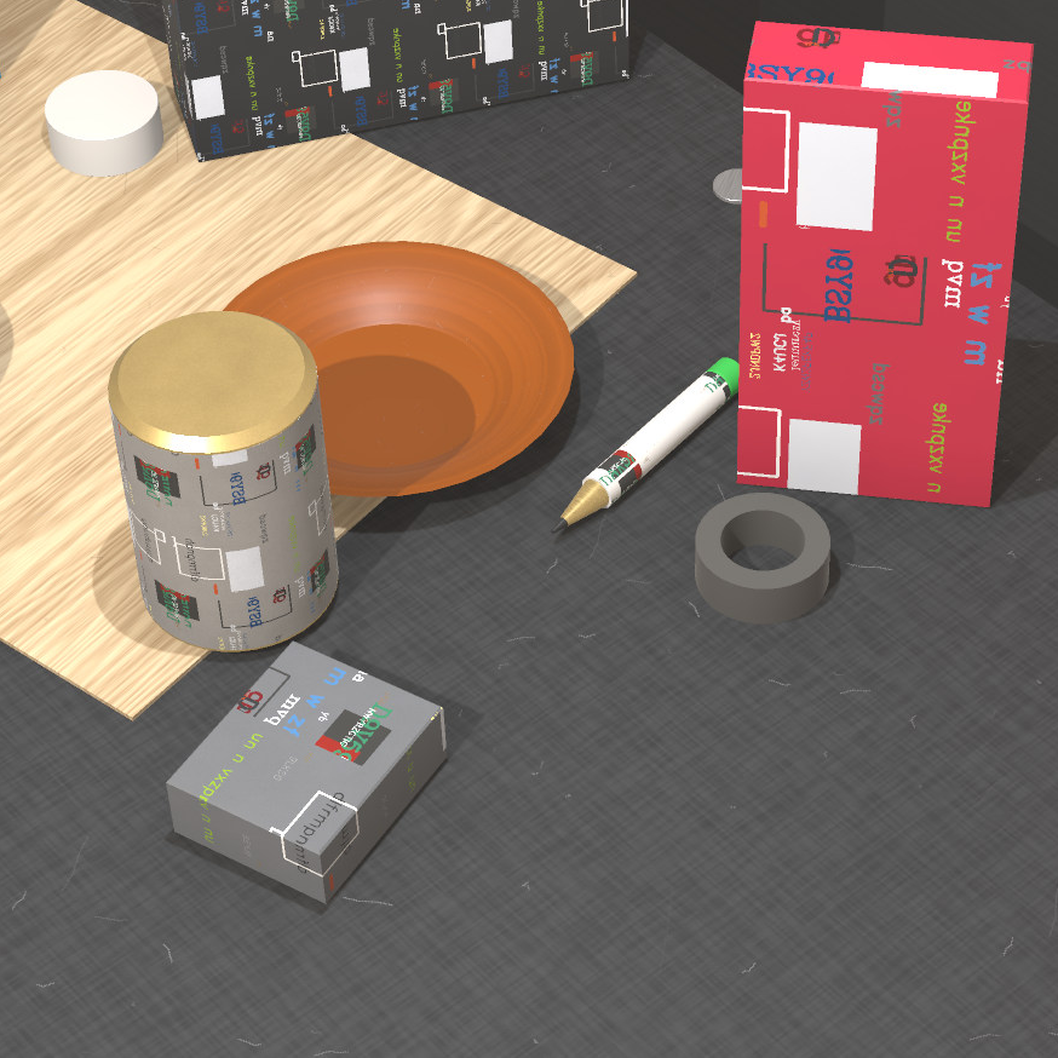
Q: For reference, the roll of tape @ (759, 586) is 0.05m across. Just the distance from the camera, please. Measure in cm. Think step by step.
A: Physical size ≈ 5.0 cm (from the question)
Opposite edges: (695, 558), (828, 558)
Size in pixels = 828 − 695 = 133 px
Focal length ≈ 3230 px
Depth = focal length × physical size / size in pixels = 3230 × 5.0 / 133 = 121.4 cm
